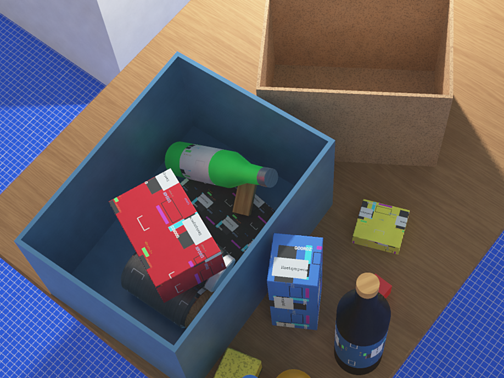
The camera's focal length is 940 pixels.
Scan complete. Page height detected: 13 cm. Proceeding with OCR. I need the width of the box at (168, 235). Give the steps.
Distance ≈ 138.3 cm
Edge pixels: (136, 252), (200, 217)
Size in pixels = √((200 - 136)² + (252 - 217)²) = 73 px
Actual size = distance × size in pixels / focal length = 138.3 × 73 / 940 = 10.7 cm
